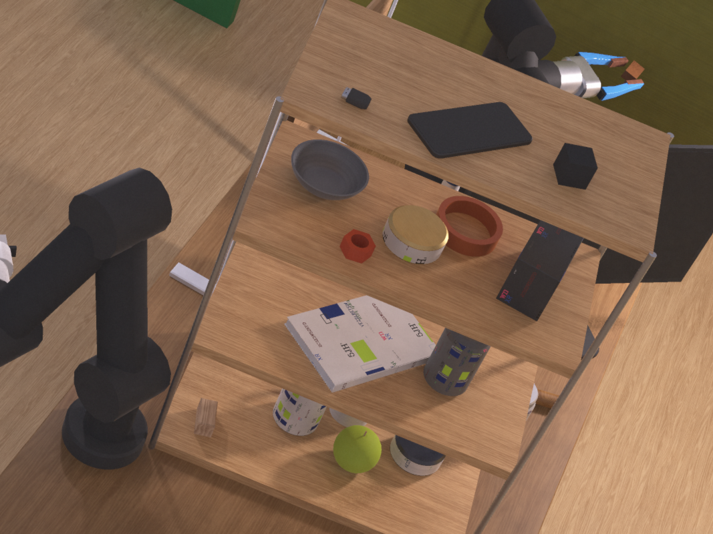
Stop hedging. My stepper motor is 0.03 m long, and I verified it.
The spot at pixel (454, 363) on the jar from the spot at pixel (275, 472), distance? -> About 0.35 m.
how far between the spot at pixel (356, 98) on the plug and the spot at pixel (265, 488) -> About 0.7 m.
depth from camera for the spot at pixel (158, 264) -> About 3.55 m.
